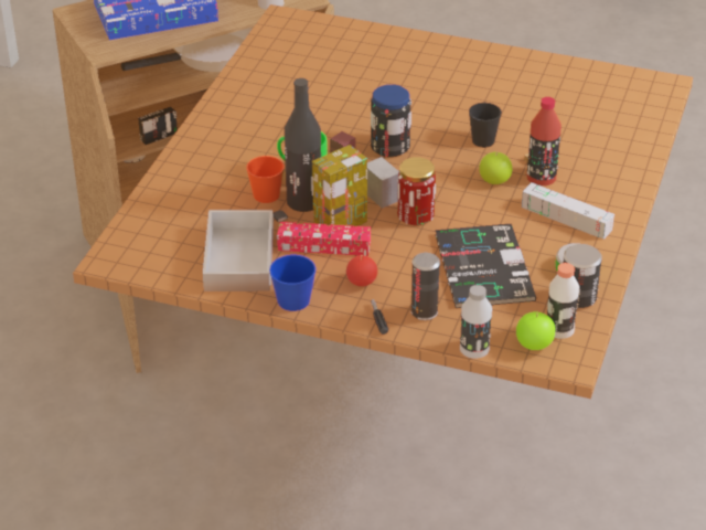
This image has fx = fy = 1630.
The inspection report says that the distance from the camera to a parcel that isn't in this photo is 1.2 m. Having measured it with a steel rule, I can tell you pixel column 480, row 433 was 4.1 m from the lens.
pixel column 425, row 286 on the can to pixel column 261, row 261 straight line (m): 0.38
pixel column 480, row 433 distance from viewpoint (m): 4.1
